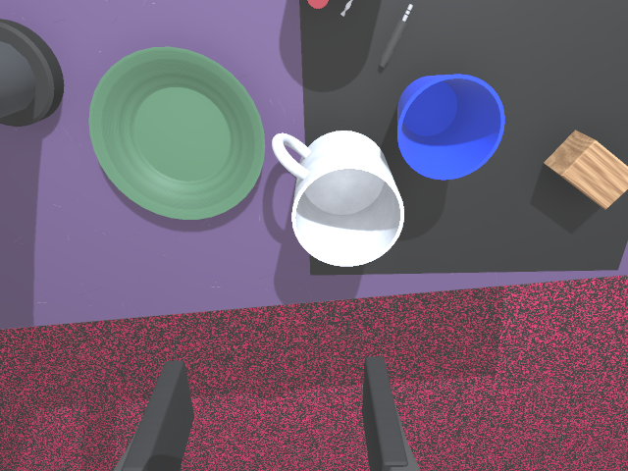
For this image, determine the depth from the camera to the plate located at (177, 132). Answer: 0.43 meters
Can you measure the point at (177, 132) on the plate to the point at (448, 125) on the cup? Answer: 0.26 meters
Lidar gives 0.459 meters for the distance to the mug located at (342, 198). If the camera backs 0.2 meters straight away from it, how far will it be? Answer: 0.659 meters
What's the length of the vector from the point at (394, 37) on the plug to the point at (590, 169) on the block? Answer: 0.213 meters
